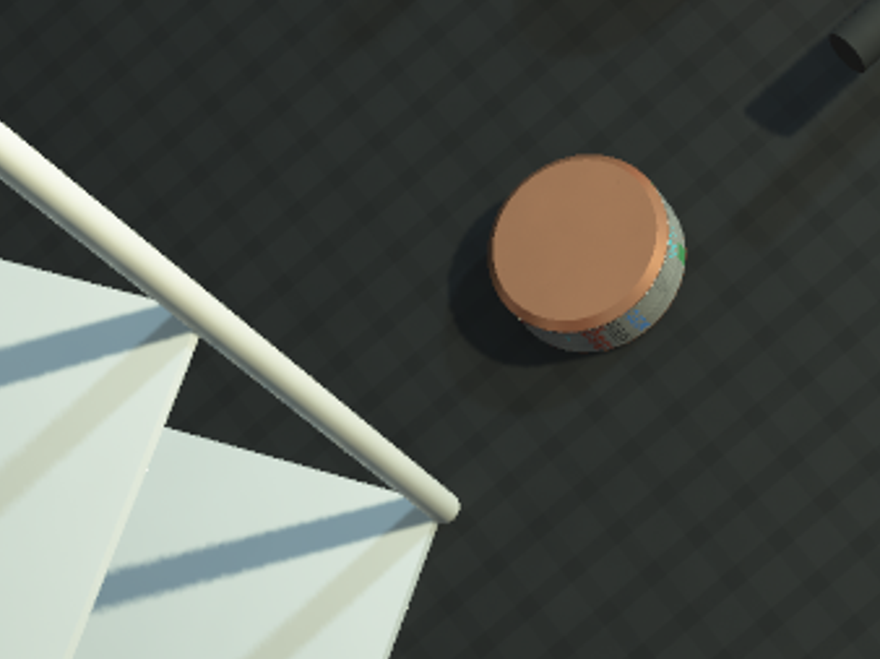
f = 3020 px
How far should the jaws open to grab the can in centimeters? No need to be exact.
9
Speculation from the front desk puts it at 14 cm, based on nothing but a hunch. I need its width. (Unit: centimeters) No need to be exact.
9
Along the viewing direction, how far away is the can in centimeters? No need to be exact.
134
